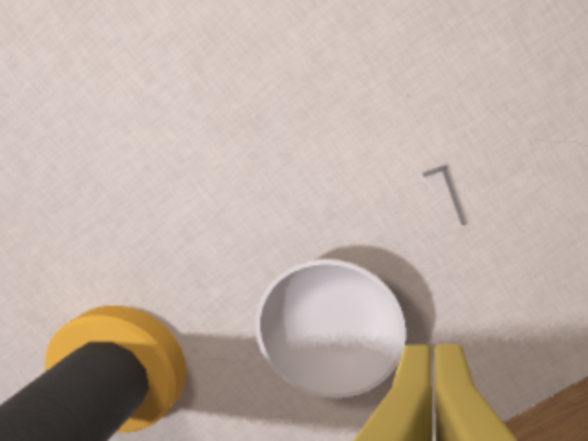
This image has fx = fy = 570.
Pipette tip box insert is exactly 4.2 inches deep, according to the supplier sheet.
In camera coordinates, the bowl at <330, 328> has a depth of 15.2 inches.
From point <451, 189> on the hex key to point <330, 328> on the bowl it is 4.9 inches.
